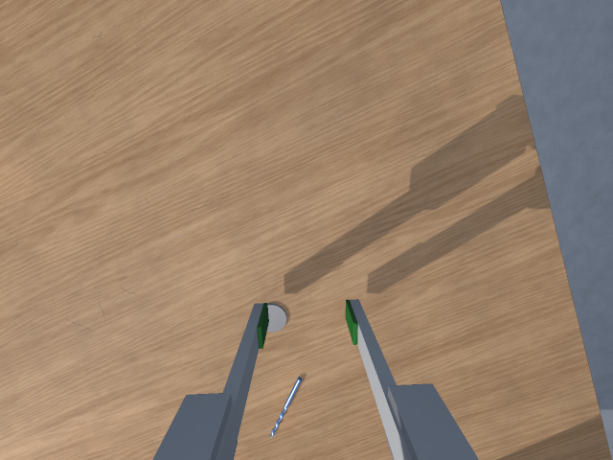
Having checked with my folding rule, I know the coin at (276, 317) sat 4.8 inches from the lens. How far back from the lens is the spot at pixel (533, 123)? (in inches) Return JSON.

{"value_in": 22.7}

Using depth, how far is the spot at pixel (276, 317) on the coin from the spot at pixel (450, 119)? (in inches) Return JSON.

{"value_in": 4.8}

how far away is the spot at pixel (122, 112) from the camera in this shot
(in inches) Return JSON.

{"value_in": 4}

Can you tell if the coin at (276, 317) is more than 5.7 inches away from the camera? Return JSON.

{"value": false}

